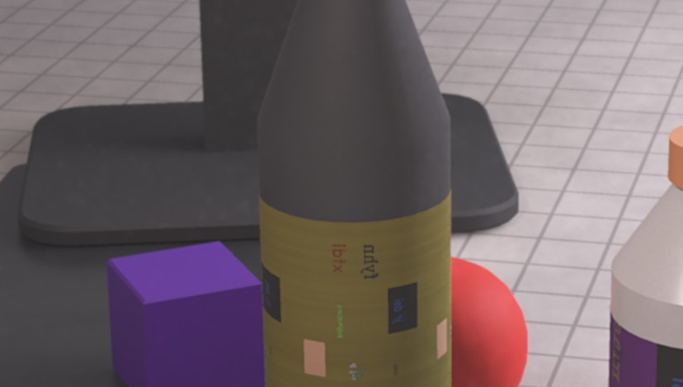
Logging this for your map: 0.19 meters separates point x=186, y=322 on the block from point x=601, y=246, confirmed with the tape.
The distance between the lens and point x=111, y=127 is 0.93 meters.
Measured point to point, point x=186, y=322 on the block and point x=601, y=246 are 0.19 meters apart.
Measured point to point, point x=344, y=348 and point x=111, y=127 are 0.35 meters apart.
